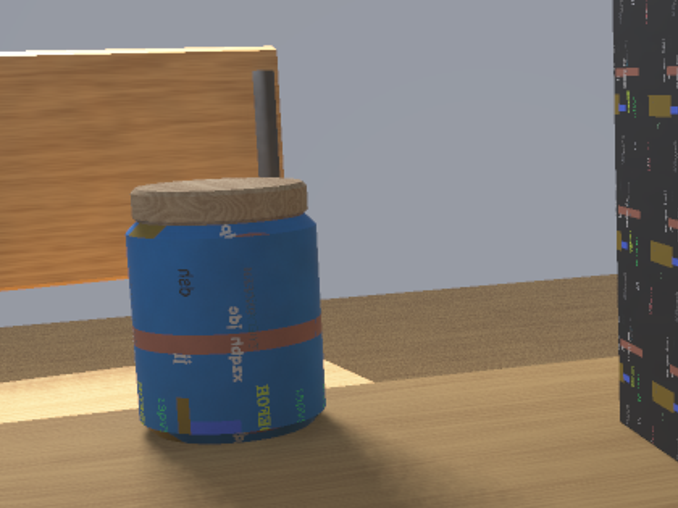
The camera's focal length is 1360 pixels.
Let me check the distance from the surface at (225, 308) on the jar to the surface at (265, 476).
80 millimeters

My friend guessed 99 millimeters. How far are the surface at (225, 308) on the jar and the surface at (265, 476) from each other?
80 millimeters

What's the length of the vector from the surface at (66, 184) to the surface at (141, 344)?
1085 millimeters

